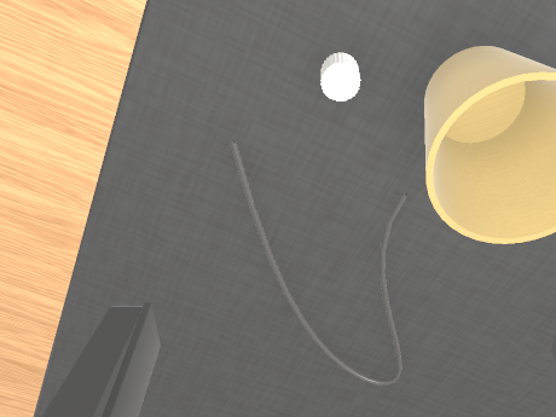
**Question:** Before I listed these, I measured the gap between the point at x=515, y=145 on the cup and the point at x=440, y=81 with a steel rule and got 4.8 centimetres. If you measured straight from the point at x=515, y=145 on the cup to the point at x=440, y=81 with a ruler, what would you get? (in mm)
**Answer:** According to the information above, 48 millimetres.

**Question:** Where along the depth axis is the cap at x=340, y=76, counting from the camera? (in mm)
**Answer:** It's 227 millimetres away.

